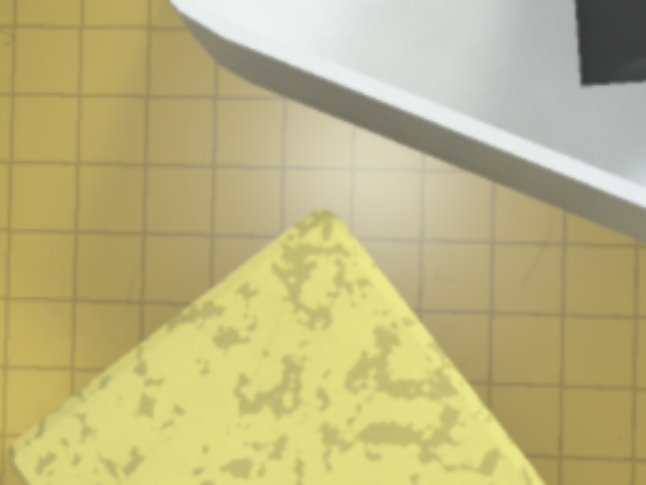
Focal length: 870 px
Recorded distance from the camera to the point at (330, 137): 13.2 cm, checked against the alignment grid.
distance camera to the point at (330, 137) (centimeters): 13.2
